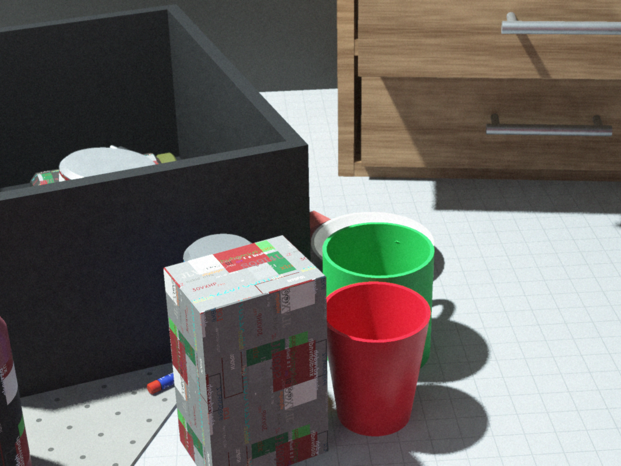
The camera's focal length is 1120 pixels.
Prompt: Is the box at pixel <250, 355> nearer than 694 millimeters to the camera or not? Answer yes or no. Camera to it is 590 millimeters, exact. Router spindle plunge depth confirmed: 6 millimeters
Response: Yes

